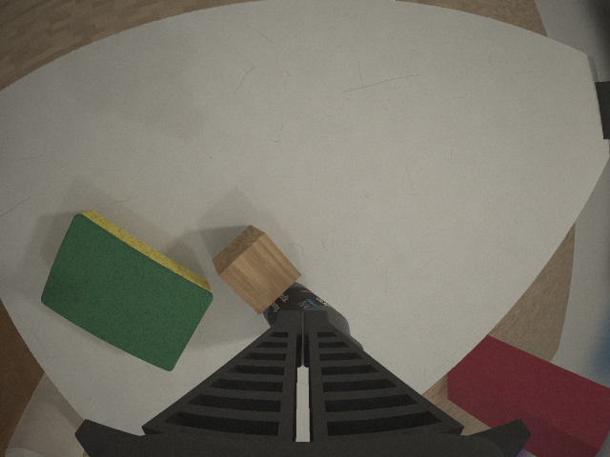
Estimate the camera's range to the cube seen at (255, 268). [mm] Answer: 187mm.
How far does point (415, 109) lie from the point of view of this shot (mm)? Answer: 274mm.
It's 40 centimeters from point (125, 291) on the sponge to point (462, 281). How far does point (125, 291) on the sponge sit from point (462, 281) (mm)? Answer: 400mm.
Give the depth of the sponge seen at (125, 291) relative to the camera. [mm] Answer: 170mm.
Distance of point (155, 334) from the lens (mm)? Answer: 182mm.
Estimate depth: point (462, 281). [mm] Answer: 370mm.
